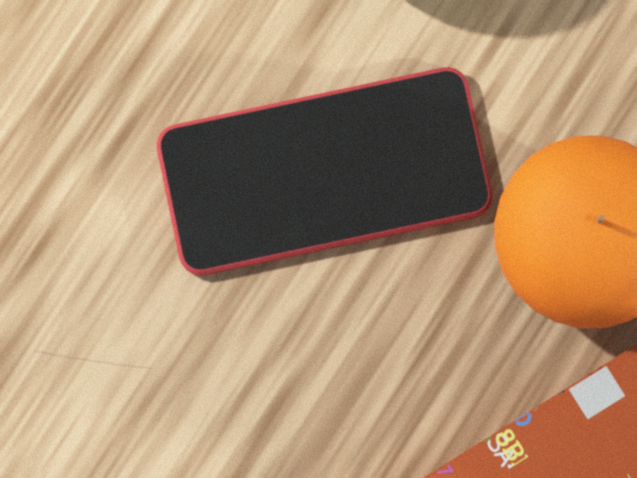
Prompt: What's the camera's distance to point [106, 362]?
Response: About 43.1 inches.

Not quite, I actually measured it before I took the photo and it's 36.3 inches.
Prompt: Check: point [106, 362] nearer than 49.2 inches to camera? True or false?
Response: True.

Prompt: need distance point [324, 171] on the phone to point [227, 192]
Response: About 1.5 inches.

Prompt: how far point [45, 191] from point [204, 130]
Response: About 2.5 inches.

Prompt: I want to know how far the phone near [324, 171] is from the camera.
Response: About 36.3 inches.

